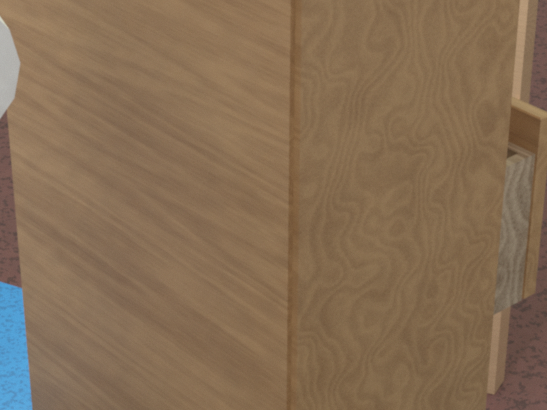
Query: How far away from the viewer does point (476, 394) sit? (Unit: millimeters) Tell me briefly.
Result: 1143 millimeters.
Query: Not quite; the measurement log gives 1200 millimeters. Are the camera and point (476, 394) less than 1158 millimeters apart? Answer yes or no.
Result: No.
